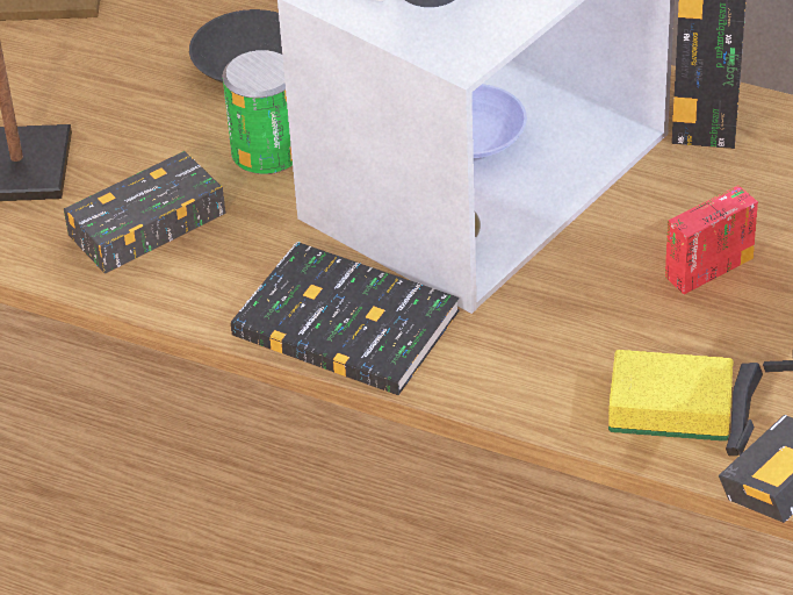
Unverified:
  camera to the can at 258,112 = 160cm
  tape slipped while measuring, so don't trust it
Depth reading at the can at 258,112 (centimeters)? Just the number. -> 224
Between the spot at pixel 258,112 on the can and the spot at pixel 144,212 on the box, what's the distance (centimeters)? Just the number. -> 15
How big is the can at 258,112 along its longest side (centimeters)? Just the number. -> 13
